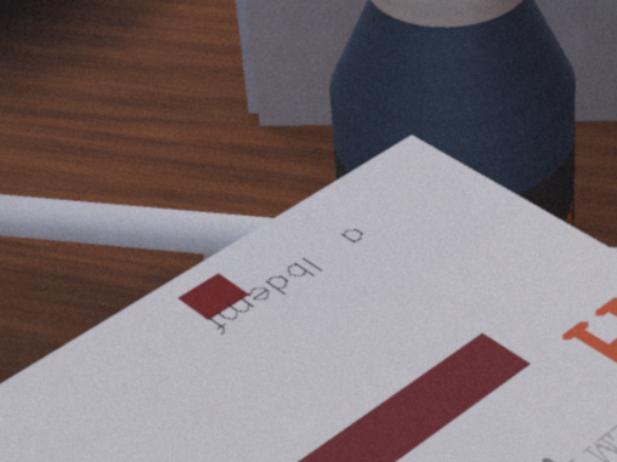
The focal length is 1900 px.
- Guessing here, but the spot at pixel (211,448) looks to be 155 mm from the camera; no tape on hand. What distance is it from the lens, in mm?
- roughly 187 mm
